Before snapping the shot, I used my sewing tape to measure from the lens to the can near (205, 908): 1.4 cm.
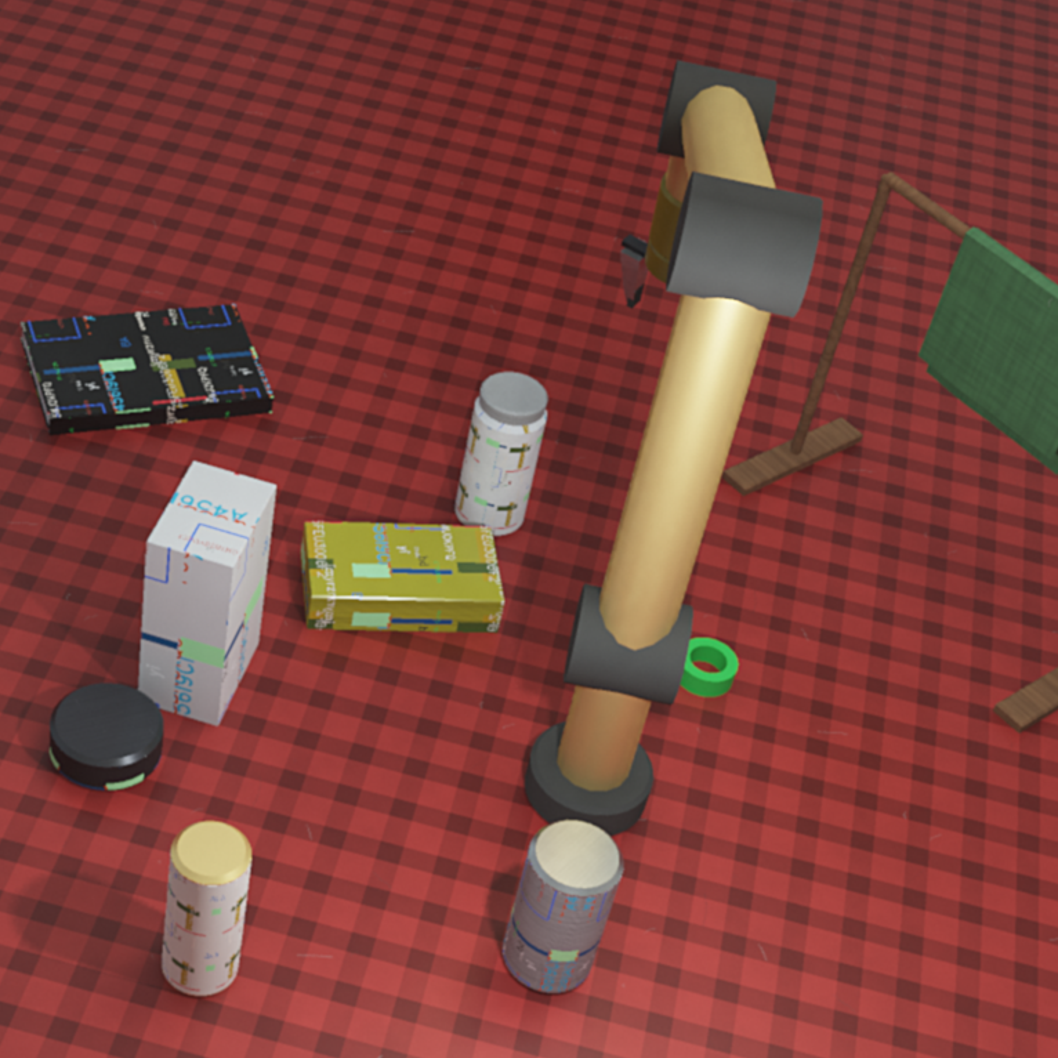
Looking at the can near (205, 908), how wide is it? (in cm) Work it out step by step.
1.4 cm can't be right, so I'll go by the picture.
Distance from the camera ≈ 138.3 cm
Edges: (166, 905), (243, 911)
Size in the image = √((243 - 166)² + (911 - 905)²) = 77 px
Focal length ≈ 2080 px
Physical size = distance from the camera · size in the image / focal length = 138.3 · 77 / 2080 = 5.1 cm
